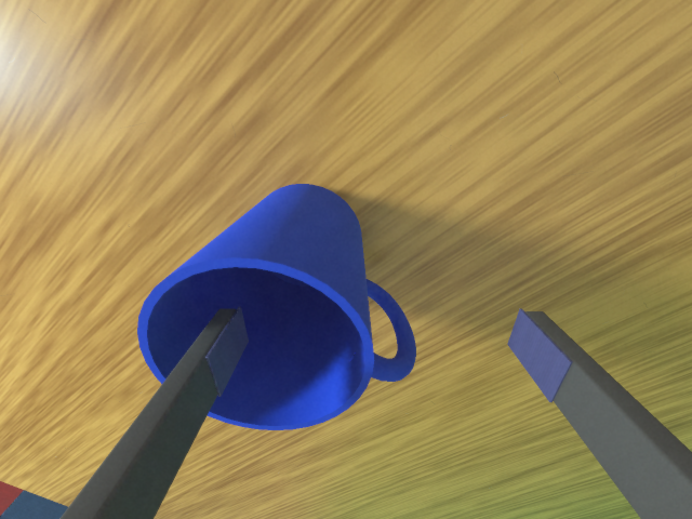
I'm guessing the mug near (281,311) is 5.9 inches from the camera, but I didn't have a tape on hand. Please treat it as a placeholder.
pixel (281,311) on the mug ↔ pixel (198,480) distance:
13.7 inches
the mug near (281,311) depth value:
6.7 inches
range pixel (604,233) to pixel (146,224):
12.7 inches
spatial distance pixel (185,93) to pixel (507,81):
7.1 inches
